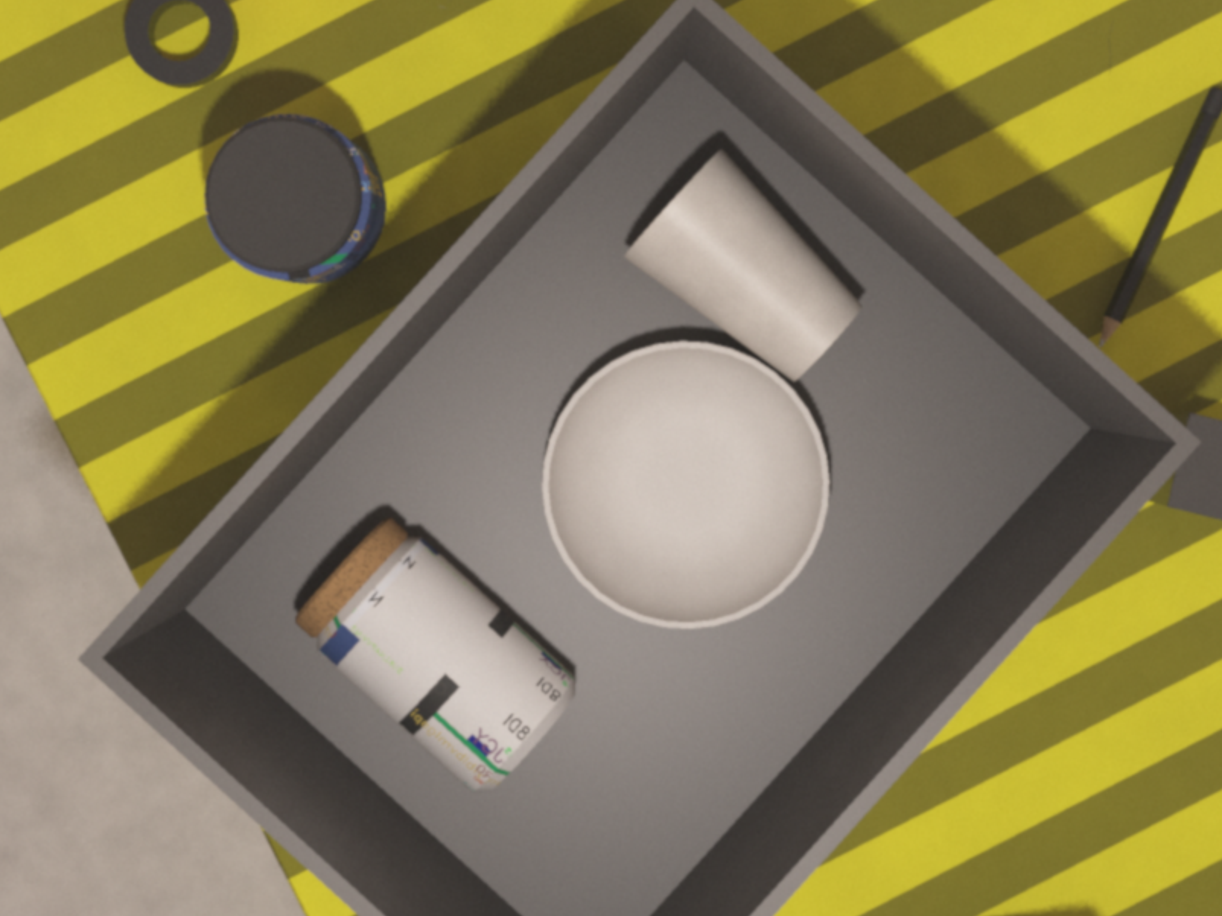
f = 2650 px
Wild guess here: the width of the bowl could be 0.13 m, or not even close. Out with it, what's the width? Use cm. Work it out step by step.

Depth ≈ 133.9 cm
Endpoints: (544, 485), (828, 485)
Size in pixels = 828 − 544 = 284 px
Physical size = depth × size in pixels ÷ focal length = 133.9 × 284 ÷ 2650 = 14.4 cm
